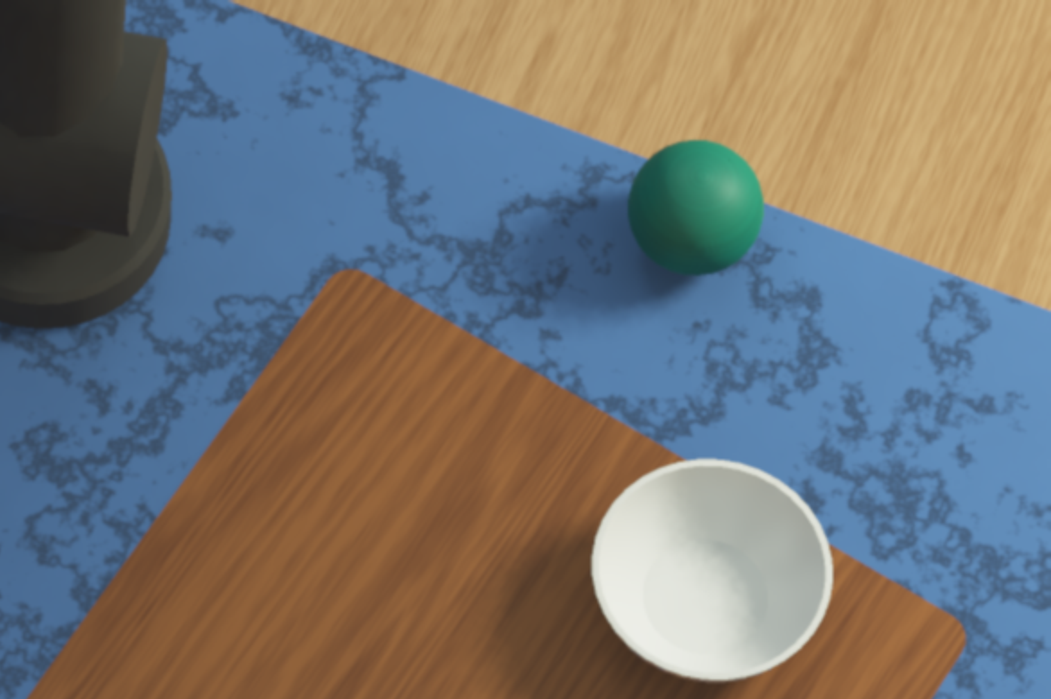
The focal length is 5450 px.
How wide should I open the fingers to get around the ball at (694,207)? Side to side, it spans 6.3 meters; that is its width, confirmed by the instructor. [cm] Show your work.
6.3 meters can't be right, so I'll go by the picture.
Distance from the camera ≈ 264.8 cm
Endpoints: (628, 207), (763, 207)
Size in the image = 763 - 628 = 135 px
True size = distance from the camera · size in the image / focal length = 264.8 · 135 / 5450 = 6.6 cm
